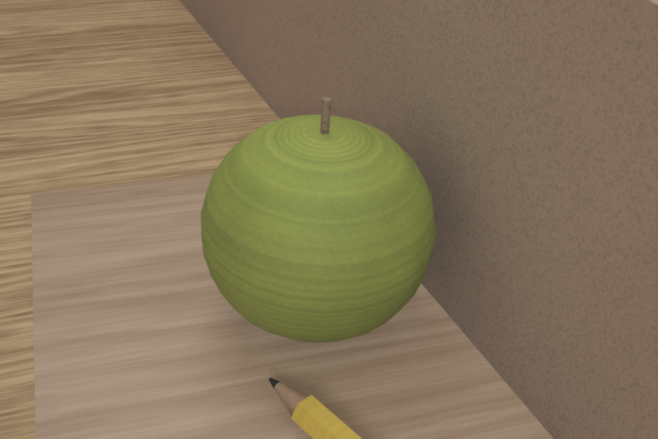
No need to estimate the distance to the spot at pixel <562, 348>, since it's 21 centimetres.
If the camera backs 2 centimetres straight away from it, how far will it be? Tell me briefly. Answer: Going by the figure you gave, it's 23 centimetres.
